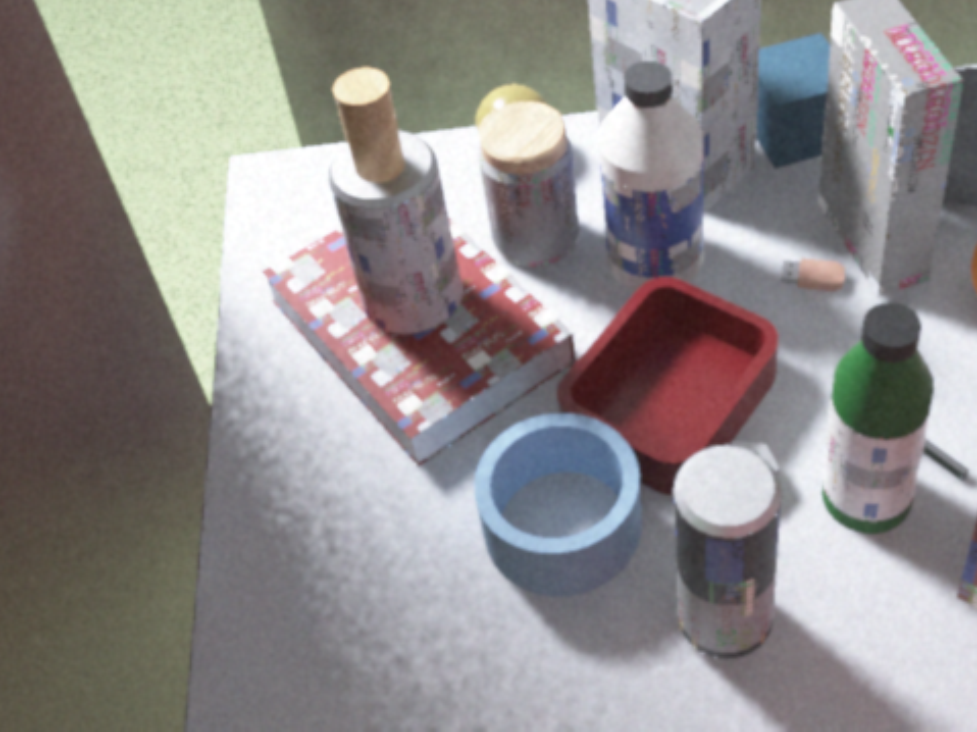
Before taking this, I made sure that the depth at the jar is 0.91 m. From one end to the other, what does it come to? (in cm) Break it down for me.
Depth ~ 91.0 cm (given)
Opposite edges: (519, 102), (536, 266)
Apparent size = sqrt((536 - 519)**2 + (266 - 102)**2) = 165 px
Focal length ~ 1390 px
Real size = depth * apparent size / focal length = 91.0 * 165 / 1390 = 10.8 cm
